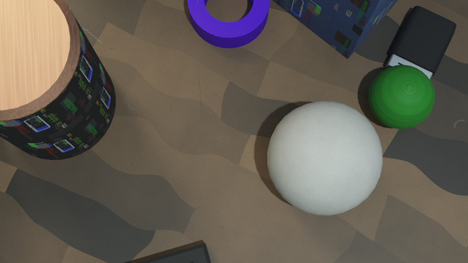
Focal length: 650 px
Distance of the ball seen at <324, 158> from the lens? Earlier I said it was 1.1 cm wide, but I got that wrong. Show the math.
Actual span ≈ 6.4 cm
Endpoints: (267, 158), (382, 158)
Span in pixels = 382 - 267 = 115 px
Distance from the camera = focal length × actual span / span in pixels = 650 × 6.4 / 115 = 36.2 cm
